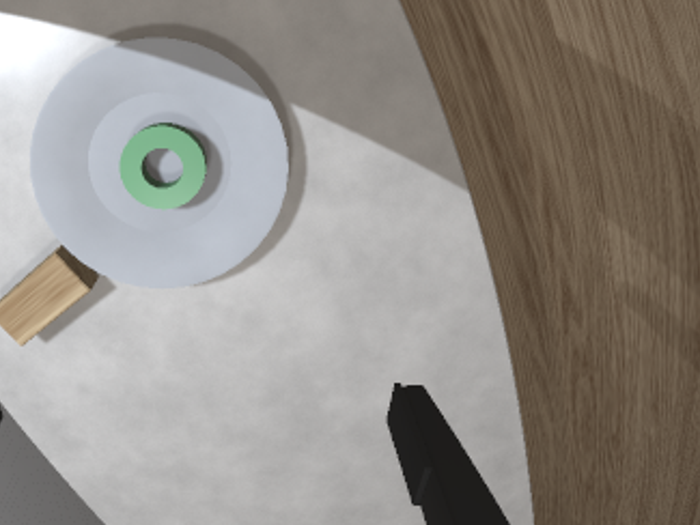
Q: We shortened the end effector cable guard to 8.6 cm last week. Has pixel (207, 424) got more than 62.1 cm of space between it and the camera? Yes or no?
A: no
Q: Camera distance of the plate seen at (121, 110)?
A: 39 cm
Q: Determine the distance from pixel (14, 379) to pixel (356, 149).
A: 39.4 cm
